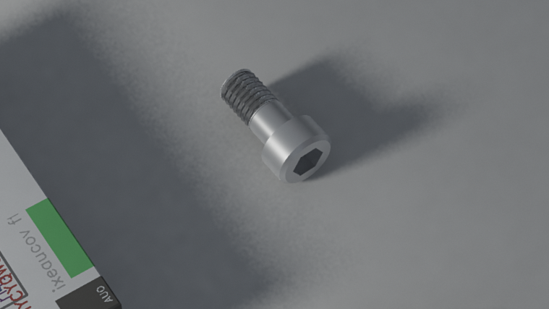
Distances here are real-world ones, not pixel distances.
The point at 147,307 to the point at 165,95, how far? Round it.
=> About 12 cm.
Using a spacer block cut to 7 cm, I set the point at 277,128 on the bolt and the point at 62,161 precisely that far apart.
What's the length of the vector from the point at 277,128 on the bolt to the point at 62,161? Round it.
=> I get 7 cm.
